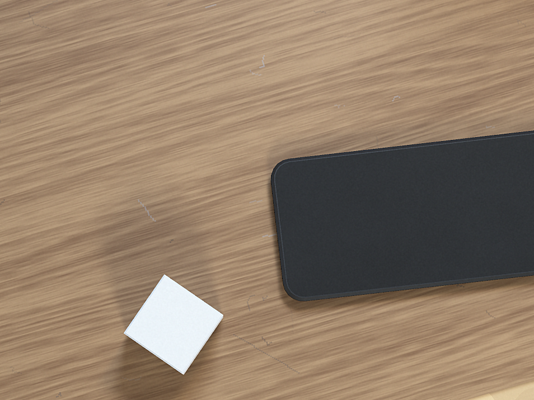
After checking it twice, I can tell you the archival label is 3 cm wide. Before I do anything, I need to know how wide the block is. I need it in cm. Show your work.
Distance ≈ 88.7 cm
Edges: (143, 303), (203, 345)
Apparent span = √((203 - 143)² + (345 - 303)²) = 73 px
Focal length ≈ 1870 px
True span = distance · apparent span / focal length = 88.7 · 73 / 1870 = 3.5 cm
